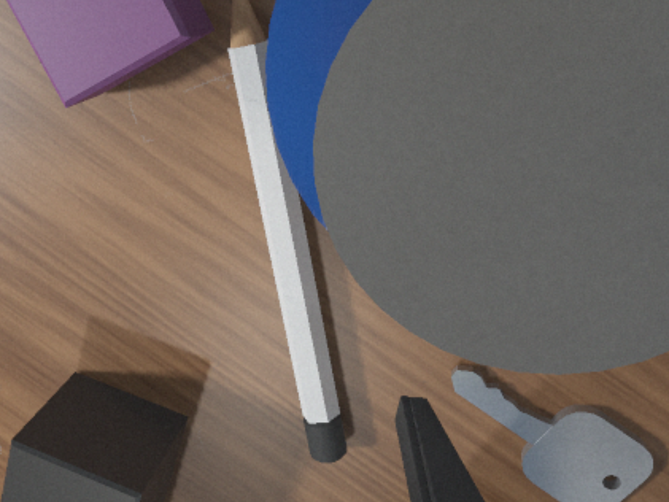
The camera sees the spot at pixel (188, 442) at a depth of 21.7 centimeters.
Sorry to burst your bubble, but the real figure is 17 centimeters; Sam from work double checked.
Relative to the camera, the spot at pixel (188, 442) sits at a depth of 17 centimeters.
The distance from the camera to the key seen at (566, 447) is 15.3 centimeters.
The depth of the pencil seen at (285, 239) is 14.3 centimeters.
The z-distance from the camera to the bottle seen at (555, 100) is 4 centimeters.
